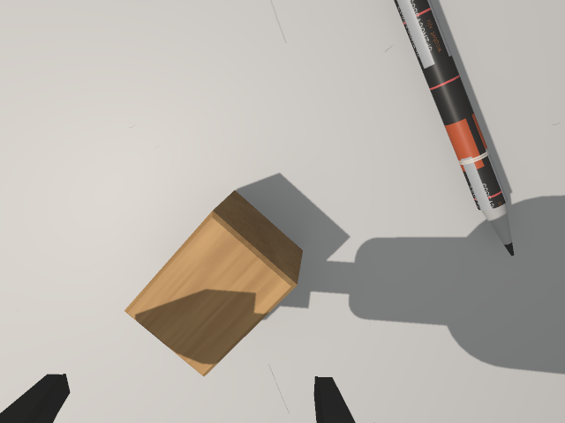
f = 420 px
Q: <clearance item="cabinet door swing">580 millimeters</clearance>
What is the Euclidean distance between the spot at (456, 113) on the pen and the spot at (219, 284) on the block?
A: roughly 101 millimeters
